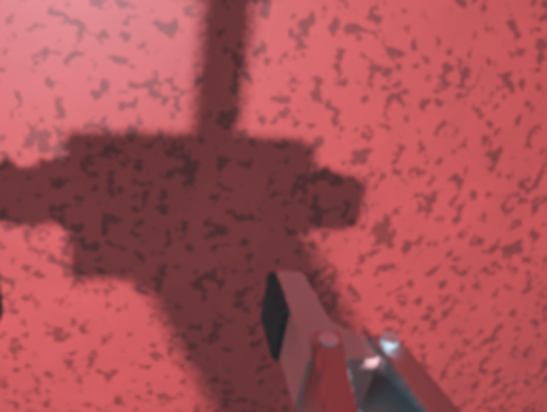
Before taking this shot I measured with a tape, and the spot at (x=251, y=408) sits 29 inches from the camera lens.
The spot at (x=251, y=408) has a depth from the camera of 29 inches.
